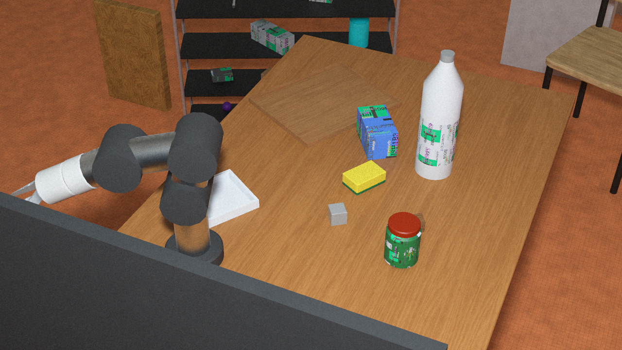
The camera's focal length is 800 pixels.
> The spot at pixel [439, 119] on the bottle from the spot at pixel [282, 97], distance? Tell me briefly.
~0.52 m
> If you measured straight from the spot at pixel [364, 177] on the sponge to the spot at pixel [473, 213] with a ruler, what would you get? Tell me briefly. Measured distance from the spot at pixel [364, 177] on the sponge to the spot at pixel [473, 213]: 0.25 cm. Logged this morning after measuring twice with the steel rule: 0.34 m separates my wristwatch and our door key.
0.25 cm can't be right. It looks like about 0.25 m.
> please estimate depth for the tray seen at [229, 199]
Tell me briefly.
Depth: 1.79 m.
